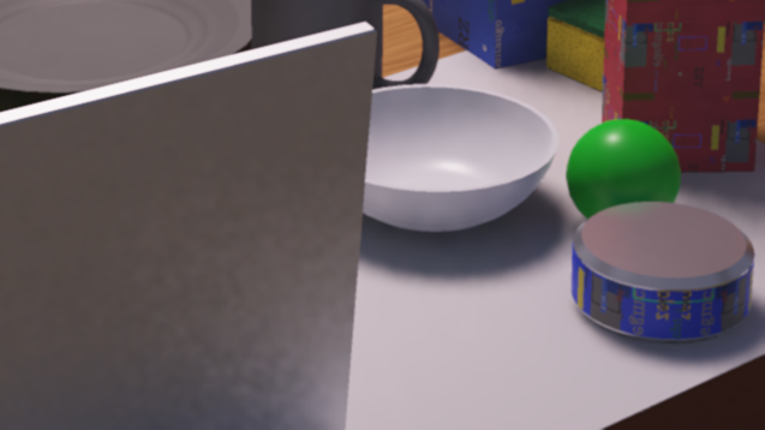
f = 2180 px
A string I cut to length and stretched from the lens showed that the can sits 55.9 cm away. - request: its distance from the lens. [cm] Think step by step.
Depth = 55.9 cm (from the question)
So the depth is 55.9 cm.
